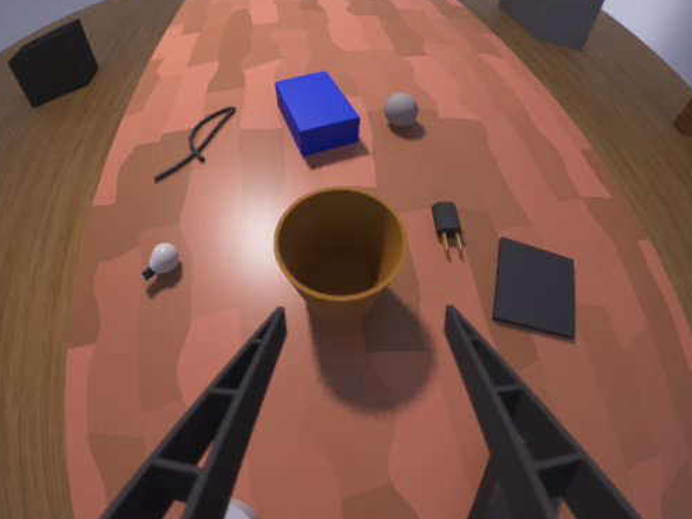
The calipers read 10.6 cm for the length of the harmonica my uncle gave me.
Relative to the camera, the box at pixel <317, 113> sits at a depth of 34.5 cm.
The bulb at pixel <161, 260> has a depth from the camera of 27.4 cm.
